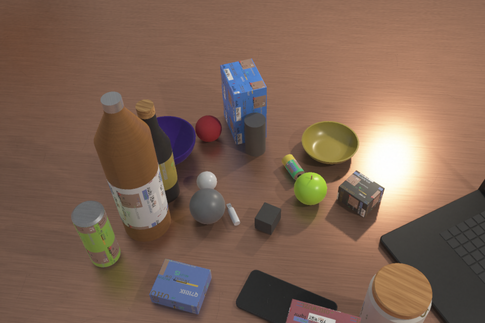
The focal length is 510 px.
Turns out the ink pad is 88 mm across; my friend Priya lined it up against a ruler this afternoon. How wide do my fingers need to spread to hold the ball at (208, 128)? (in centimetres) 5.5 cm
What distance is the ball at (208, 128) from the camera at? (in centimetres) 106 cm
